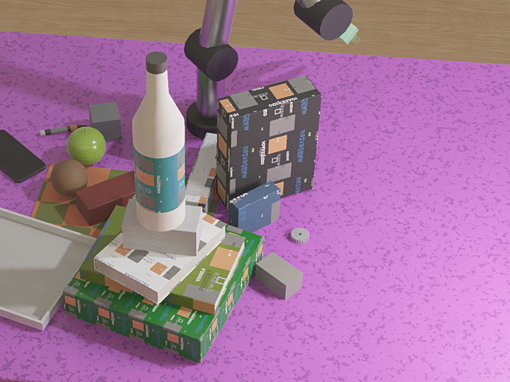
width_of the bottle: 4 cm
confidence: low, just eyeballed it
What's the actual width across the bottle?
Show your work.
Distance from the camera: about 174.3 cm
Opposite edges: (133, 142), (184, 140)
Size in pixels = sqrt((184 - 133)^2 + (142 - 140)^2) = 51 px
Focal length: about 1200 px
True size = distance from the camera * size in pixels / focal length = 174.3 * 51 / 1200 = 7.4 cm
